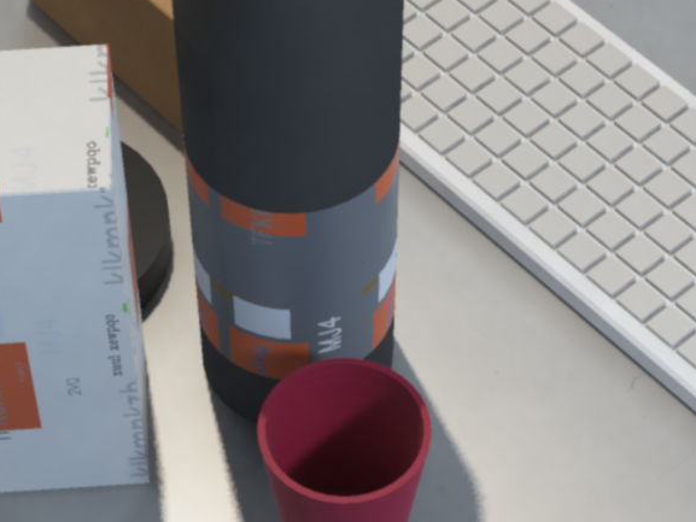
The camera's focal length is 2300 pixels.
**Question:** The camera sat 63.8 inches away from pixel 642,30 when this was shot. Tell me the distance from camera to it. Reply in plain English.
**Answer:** It's 63.8 inches.

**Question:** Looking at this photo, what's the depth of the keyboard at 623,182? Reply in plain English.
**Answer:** The camera is 59.3 inches from the keyboard at 623,182.

